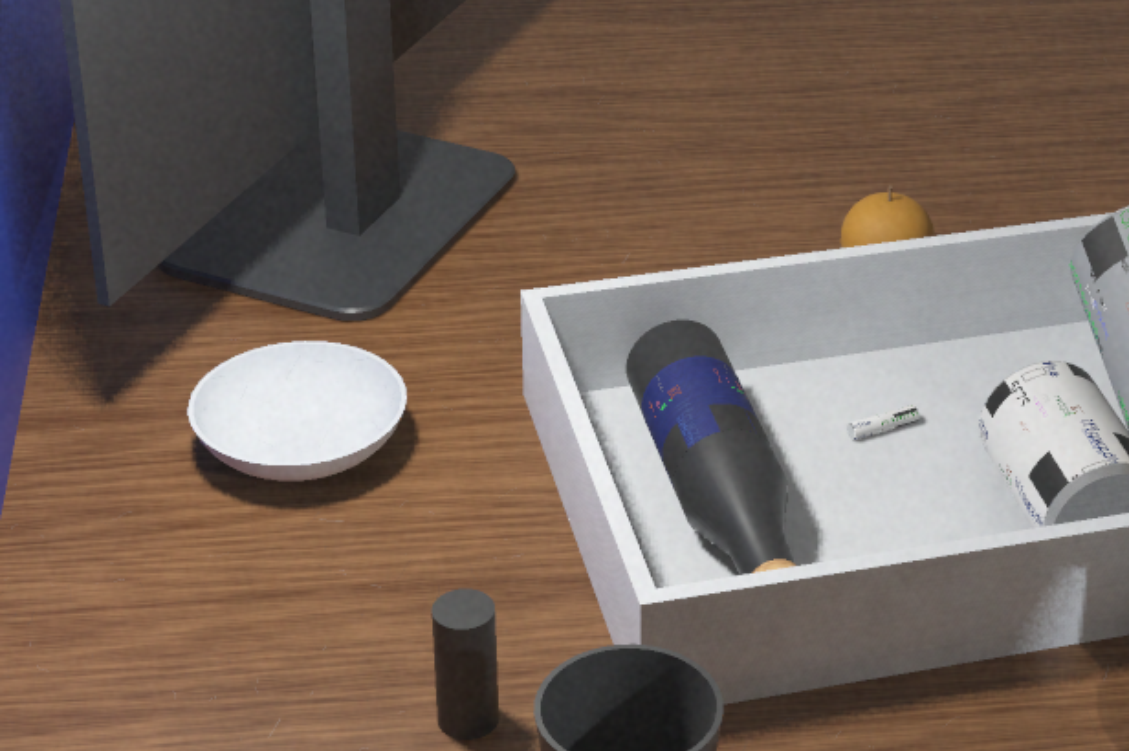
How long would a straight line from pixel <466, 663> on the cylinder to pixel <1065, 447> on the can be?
35 cm or so.

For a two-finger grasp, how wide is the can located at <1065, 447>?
7 cm wide.

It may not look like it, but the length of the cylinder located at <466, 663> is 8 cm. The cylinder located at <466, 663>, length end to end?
It's 8 cm, as stated.

